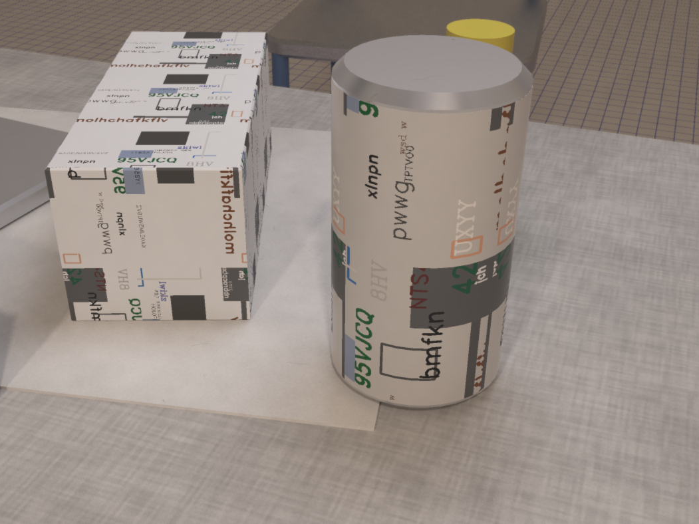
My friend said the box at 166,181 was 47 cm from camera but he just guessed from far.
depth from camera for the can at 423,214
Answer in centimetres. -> Approximately 28.5 centimeters.
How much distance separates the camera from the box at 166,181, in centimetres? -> Approximately 34.5 centimeters.
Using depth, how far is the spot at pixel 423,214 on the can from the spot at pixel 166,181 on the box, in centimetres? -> Approximately 11.2 centimeters.
